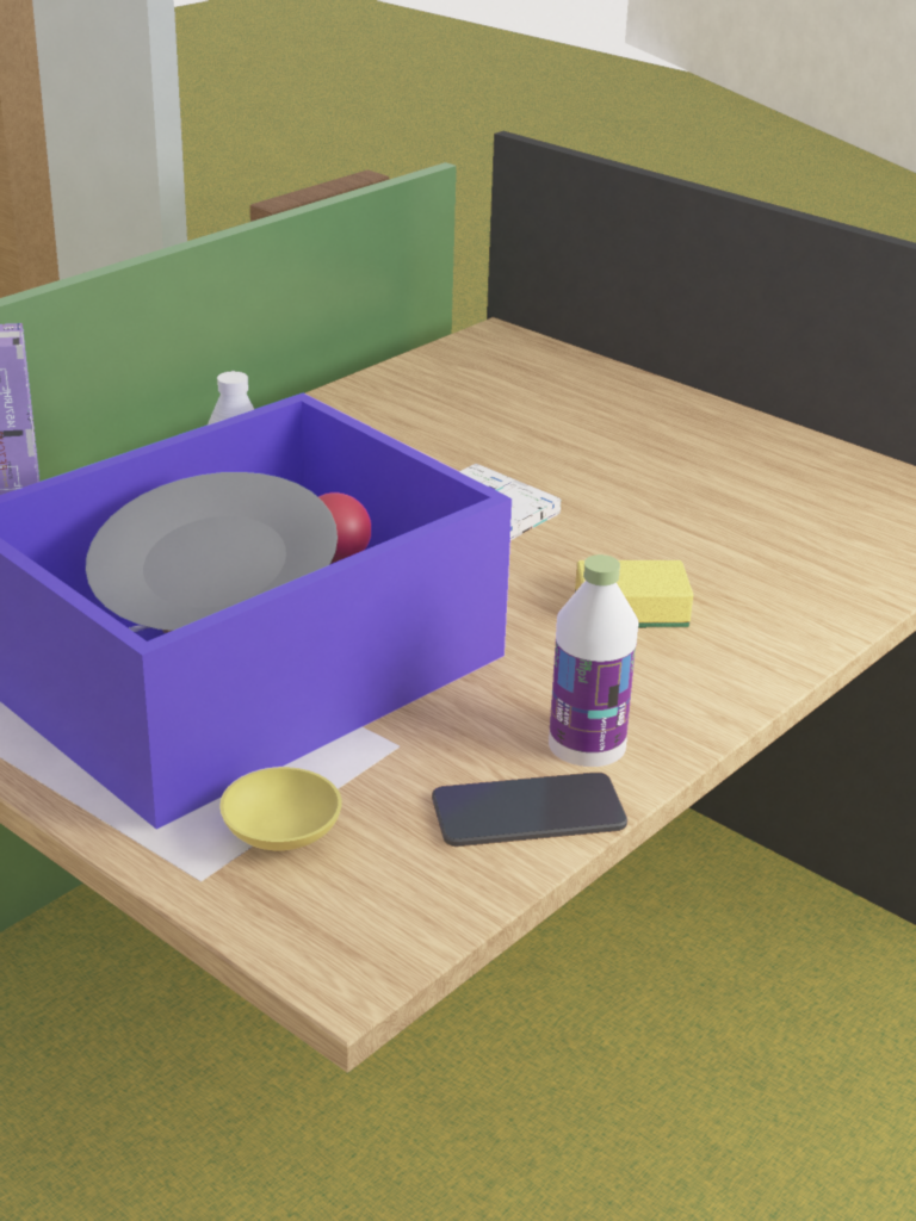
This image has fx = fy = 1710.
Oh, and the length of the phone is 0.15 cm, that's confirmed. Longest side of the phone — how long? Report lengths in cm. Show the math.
0.15 cm can't be right, so I'll go by the picture.
Depth ≈ 142.4 cm
Edge pixels: (437, 817), (619, 800)
Span in pixels = √((619 - 437)² + (817 - 800)²) = 183 px
Real span = depth · span in pixels / focal length = 142.4 · 183 / 1710 = 15.2 cm
